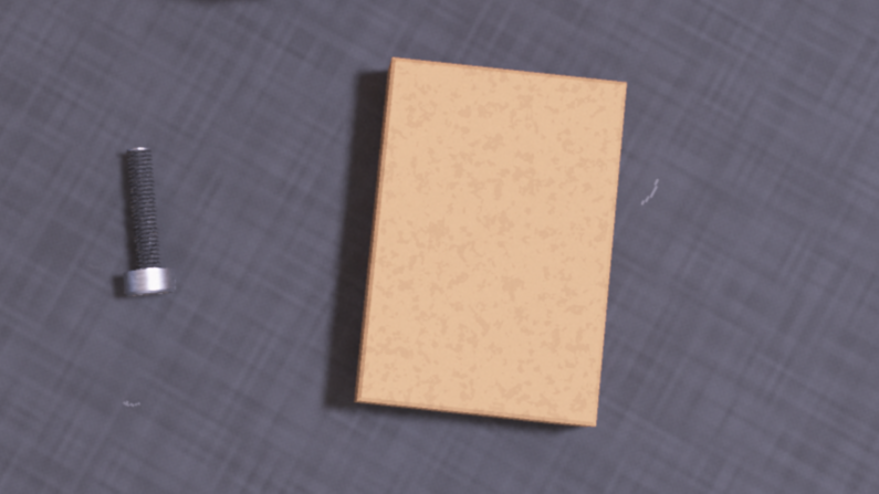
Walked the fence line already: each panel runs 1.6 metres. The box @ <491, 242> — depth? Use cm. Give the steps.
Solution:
Real size ≈ 5.2 cm
Edge pixels: (371, 230), (610, 254)
Apparent size = √((610 − 371)² + (254 − 230)²) = 240 px
Focal length ≈ 2760 px
Distance = focal length × real size ÷ apparent size = 2760 × 5.2 ÷ 240 = 59.8 cm
